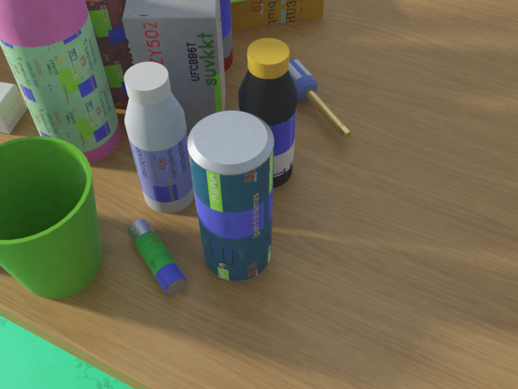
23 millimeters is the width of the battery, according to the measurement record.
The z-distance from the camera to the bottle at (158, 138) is 527 millimeters.
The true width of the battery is 23 millimeters.
